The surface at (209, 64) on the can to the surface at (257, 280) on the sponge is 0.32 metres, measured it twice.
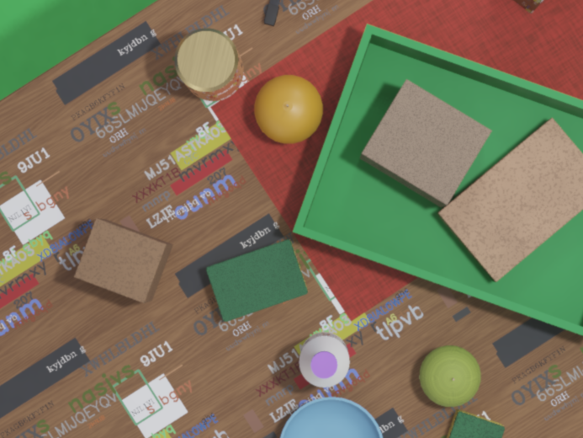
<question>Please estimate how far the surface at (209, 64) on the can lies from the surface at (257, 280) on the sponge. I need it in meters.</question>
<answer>0.32</answer>
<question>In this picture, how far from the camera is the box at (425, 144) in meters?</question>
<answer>1.91</answer>
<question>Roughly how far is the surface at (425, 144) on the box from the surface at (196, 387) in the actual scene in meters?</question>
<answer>0.49</answer>
